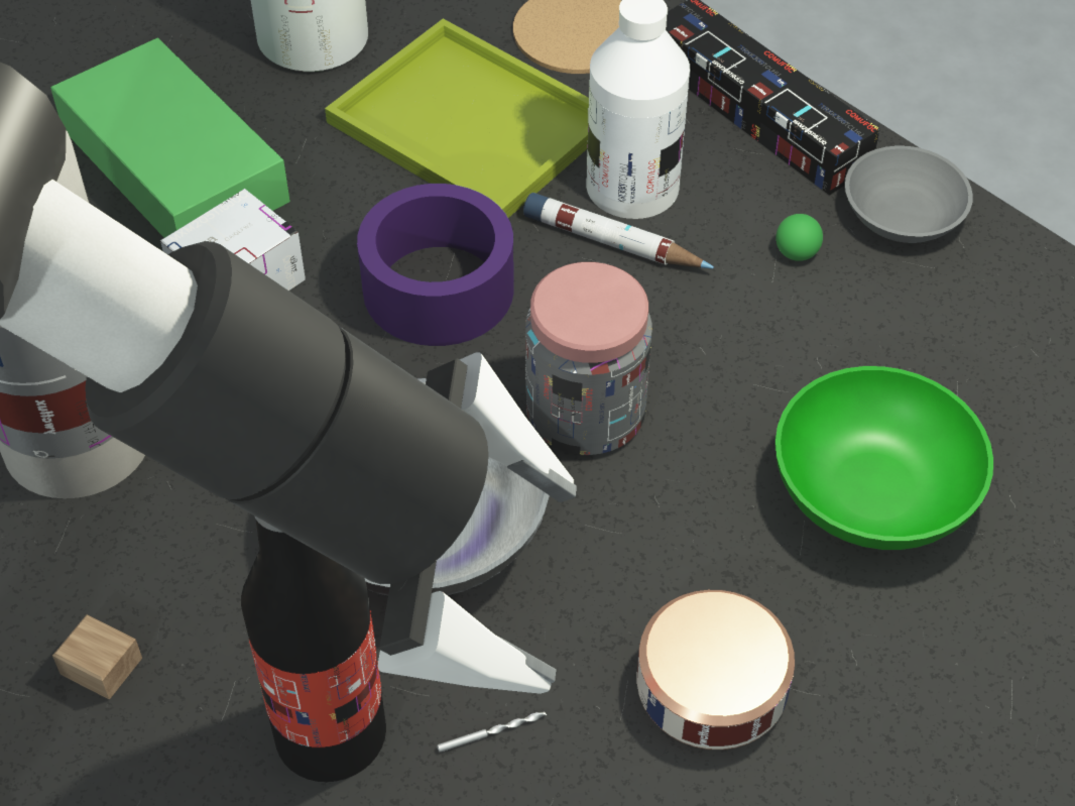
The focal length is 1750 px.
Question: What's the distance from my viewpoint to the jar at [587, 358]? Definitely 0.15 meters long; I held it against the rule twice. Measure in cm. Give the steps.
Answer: Actual size = 15.0 cm (as stated)
Edges: (588, 262), (588, 454)
Size in the image = 454 - 262 = 192 px
Depth = focal length × actual size / size in the image = 1750 × 15.0 / 192 = 136.7 cm
